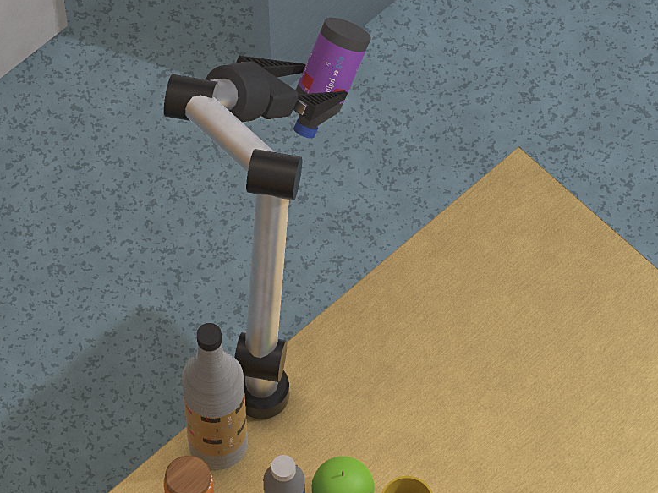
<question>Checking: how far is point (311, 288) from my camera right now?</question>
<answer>5.25 m.</answer>
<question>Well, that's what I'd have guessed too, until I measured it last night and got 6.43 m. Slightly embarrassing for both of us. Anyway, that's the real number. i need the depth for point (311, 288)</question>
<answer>6.43 m.</answer>
